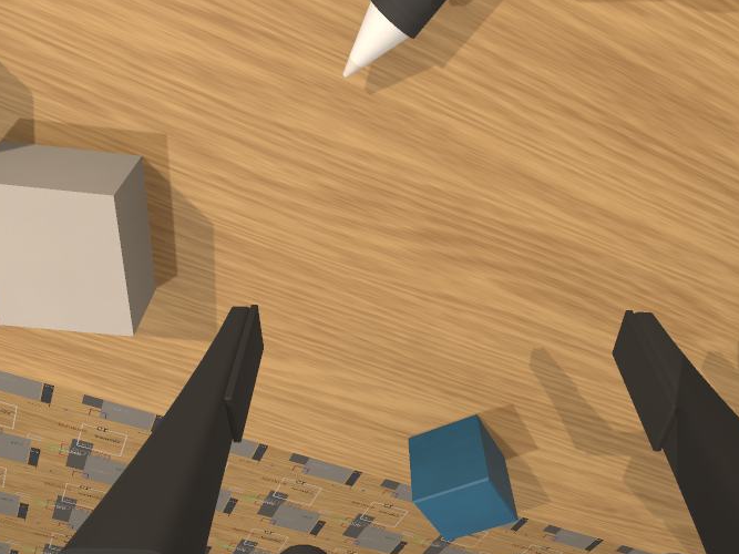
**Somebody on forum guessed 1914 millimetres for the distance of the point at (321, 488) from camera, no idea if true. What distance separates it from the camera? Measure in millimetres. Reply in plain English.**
The point at (321, 488) has a depth from the camera of 1533 mm.

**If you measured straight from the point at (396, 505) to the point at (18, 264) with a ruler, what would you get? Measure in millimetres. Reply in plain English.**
Going straight from the point at (396, 505) to the point at (18, 264) covers 1515 mm.

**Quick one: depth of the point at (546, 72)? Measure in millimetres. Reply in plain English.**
The point at (546, 72) is at a depth of 194 mm.

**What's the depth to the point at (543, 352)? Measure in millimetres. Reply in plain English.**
In camera coordinates, the point at (543, 352) has a depth of 266 mm.

